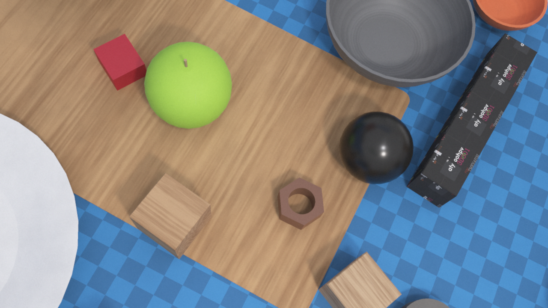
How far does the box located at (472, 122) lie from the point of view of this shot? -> 50.7 cm
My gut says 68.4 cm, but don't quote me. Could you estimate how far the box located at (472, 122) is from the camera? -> 50.7 cm
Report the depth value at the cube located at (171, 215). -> 44.6 cm
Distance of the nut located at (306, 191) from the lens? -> 49.9 cm
